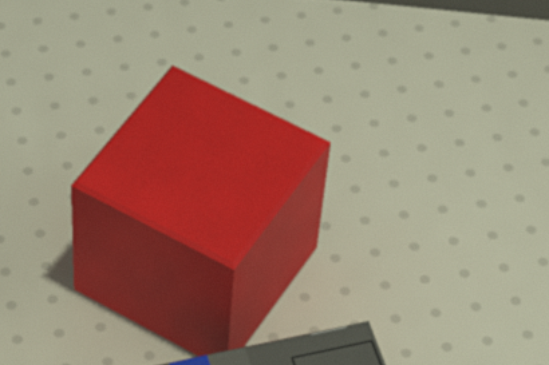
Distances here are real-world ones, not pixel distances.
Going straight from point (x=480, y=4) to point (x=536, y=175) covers 6.5 cm.
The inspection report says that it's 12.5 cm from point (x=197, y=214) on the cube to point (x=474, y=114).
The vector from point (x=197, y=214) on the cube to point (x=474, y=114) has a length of 12.5 cm.
